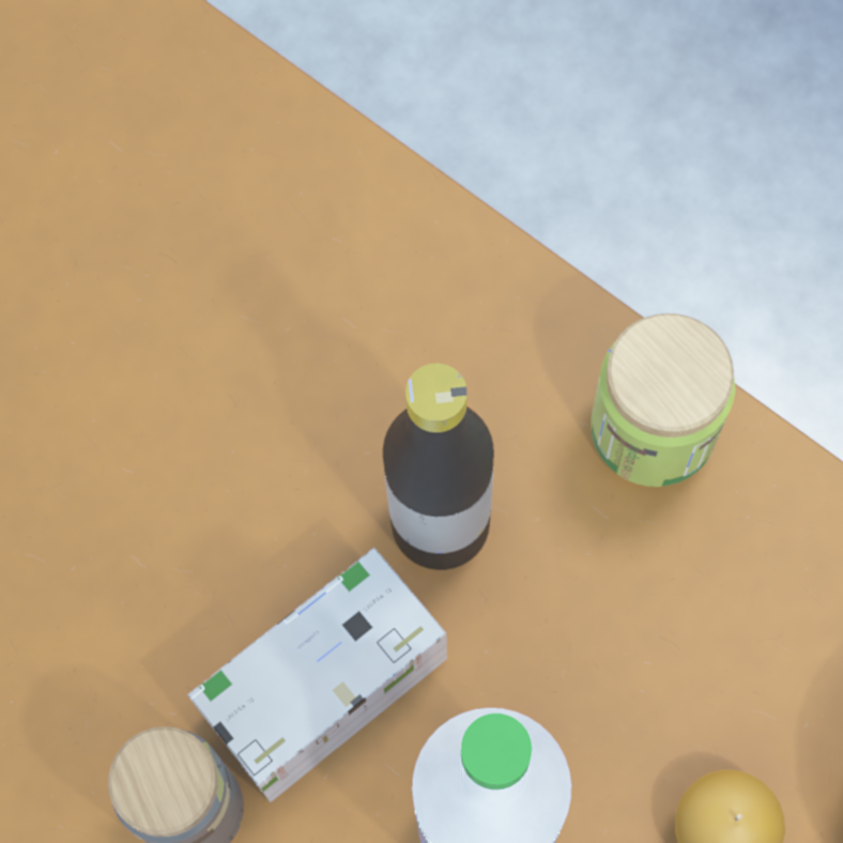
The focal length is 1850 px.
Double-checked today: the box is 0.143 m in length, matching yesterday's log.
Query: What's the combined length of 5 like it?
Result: That comes to 0.715 m.
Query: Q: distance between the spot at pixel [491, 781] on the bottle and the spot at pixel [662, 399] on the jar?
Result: A straight line from the spot at pixel [491, 781] on the bottle to the spot at pixel [662, 399] on the jar would be 0.355 m long.
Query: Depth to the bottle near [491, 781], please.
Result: The depth of the bottle near [491, 781] is 0.84 m.
